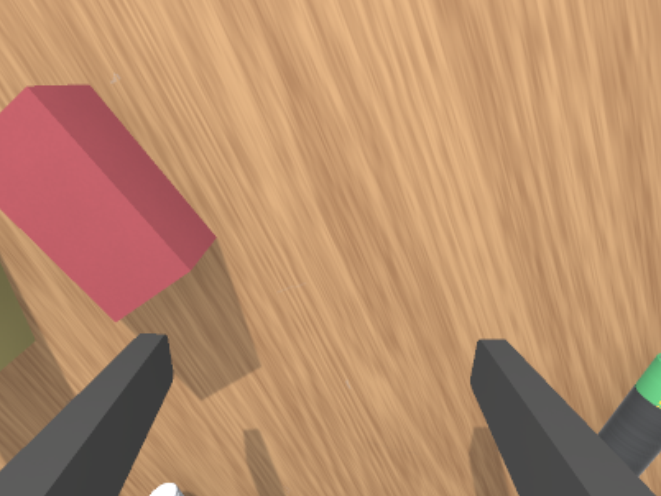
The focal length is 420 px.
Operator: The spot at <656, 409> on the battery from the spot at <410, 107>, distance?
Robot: 0.107 m
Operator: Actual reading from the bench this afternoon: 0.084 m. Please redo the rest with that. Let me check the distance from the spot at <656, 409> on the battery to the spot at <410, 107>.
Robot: 0.084 m
